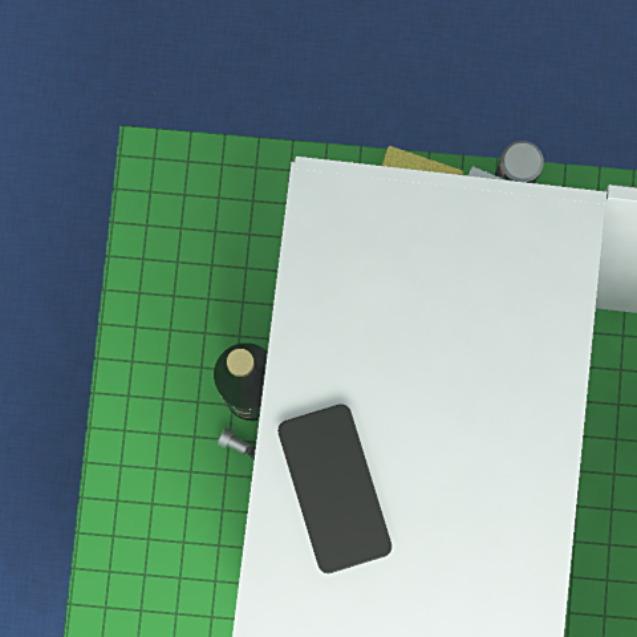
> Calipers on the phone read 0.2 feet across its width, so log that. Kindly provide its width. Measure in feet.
0.2 feet
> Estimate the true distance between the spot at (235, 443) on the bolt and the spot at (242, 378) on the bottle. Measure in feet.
0.7 feet
